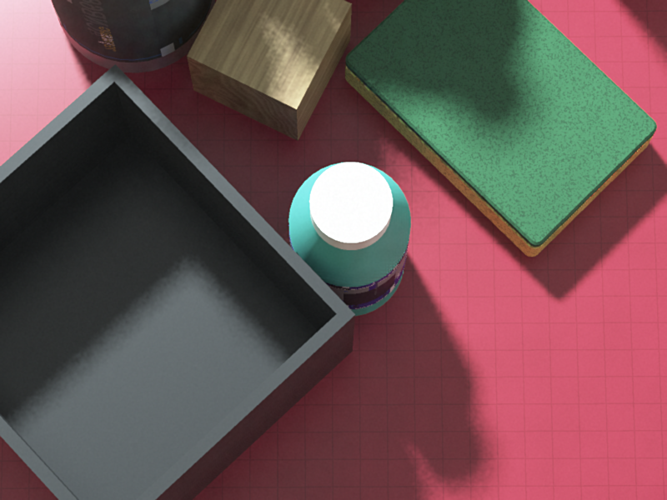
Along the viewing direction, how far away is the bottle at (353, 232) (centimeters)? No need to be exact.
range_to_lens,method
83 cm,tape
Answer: 83
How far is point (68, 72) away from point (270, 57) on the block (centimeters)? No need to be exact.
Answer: 10
